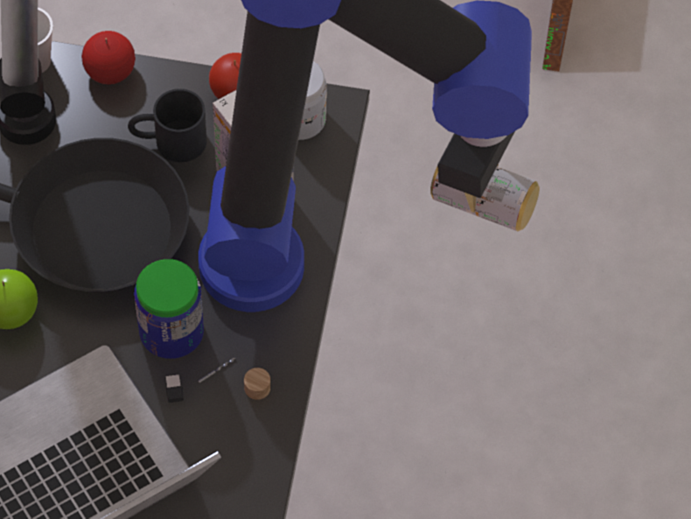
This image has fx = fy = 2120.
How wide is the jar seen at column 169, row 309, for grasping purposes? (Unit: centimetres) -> about 8 cm
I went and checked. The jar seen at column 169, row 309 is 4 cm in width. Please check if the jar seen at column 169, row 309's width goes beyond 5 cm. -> nope
